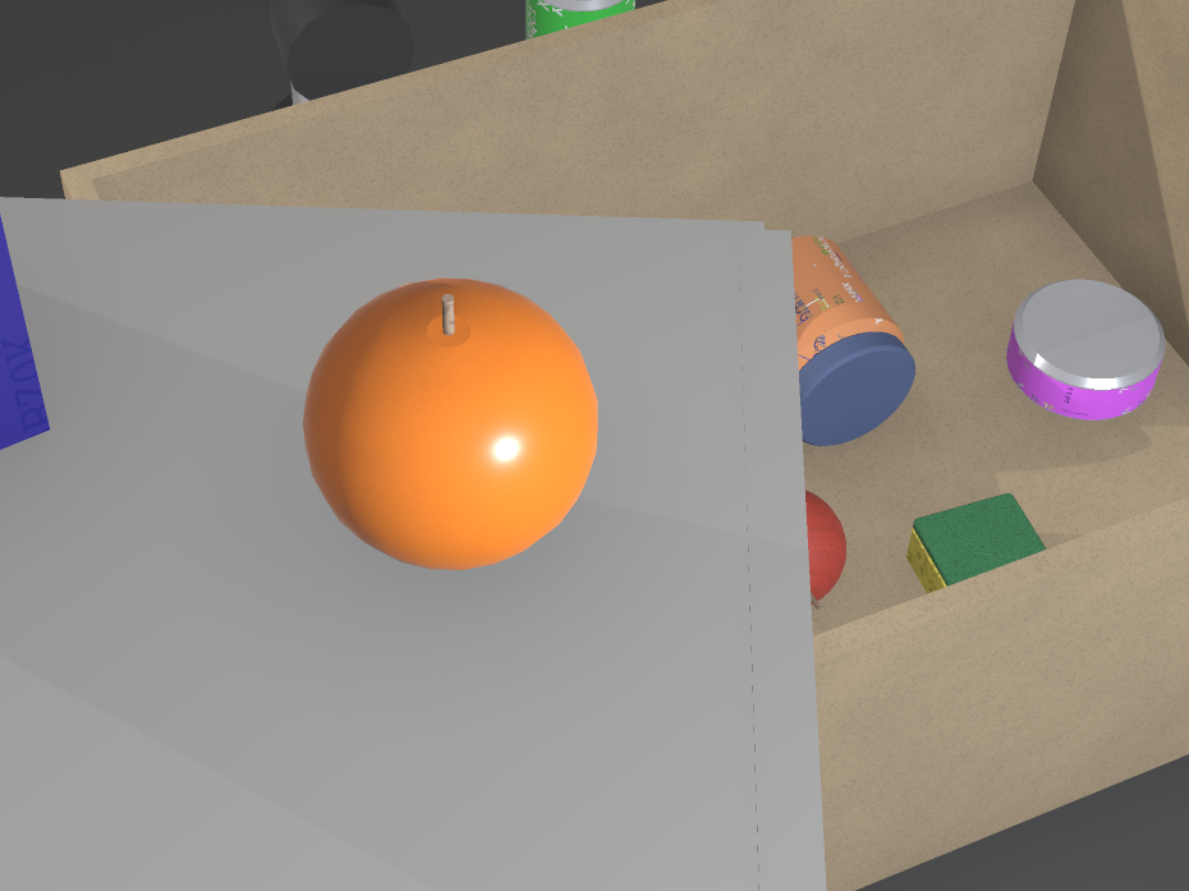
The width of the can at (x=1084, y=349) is 0.08 meters.
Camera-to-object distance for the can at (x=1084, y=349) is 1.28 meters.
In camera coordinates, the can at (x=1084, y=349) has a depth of 1.28 meters.
